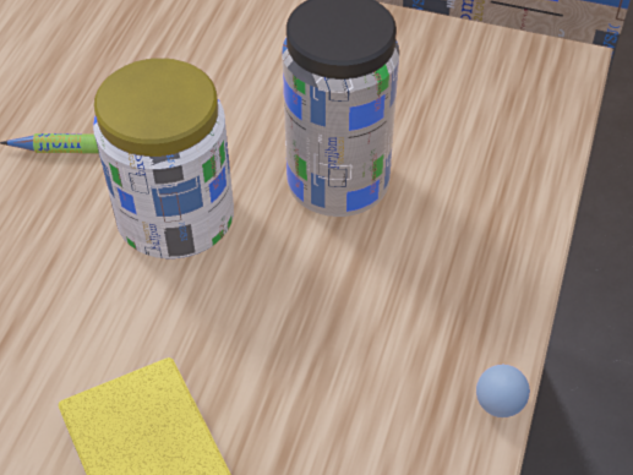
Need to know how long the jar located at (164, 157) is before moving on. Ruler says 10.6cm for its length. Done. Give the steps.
Real size ≈ 10.6 cm (your figure)
No estimate is needed, so the answer is 10.6 cm.
